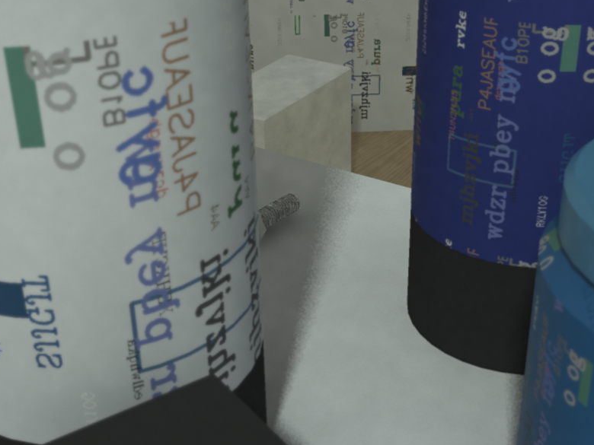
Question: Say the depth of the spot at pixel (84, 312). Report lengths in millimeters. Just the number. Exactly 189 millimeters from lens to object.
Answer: 189

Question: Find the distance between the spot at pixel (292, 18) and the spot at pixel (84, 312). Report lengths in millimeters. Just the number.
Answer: 2052

